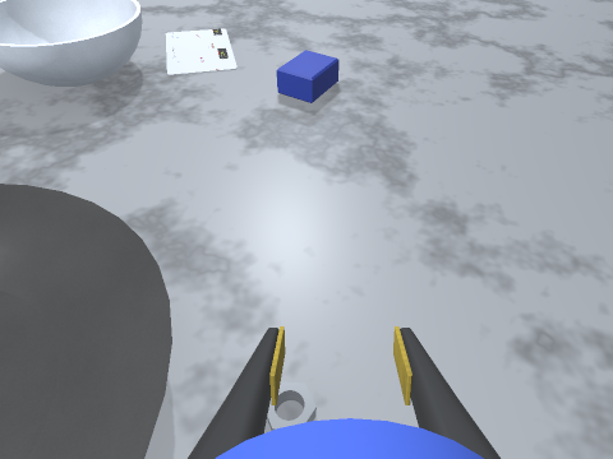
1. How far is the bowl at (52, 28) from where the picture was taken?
35 cm from the camera.
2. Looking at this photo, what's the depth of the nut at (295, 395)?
15.1 cm from the camera.
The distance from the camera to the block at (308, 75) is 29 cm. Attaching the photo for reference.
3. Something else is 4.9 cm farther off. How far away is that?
Going by the figure you gave, it's 33.9 cm.
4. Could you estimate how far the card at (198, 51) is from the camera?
36 cm from the camera.
